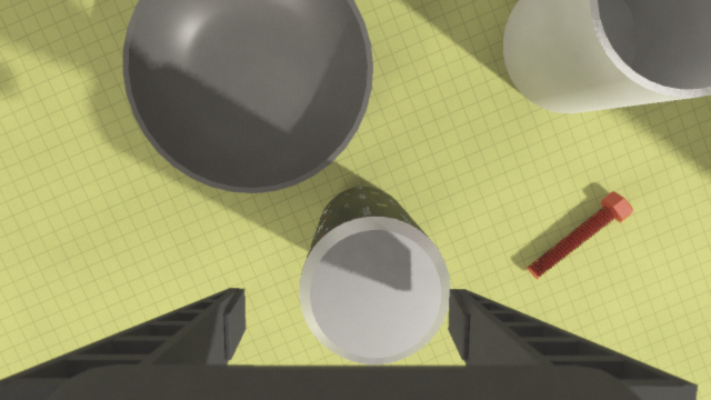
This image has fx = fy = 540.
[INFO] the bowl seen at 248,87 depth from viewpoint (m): 0.302
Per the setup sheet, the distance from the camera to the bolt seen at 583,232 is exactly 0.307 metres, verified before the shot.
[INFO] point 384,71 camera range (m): 0.307
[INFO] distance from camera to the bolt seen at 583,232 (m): 0.307
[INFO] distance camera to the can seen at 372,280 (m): 0.183
